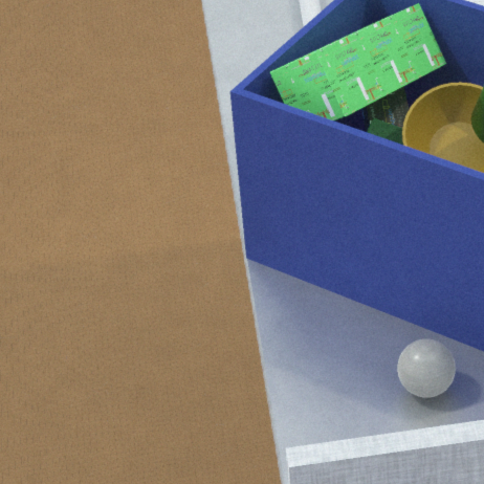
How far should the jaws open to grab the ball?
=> 0.06 m.
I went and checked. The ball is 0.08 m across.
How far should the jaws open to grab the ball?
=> 0.08 m.
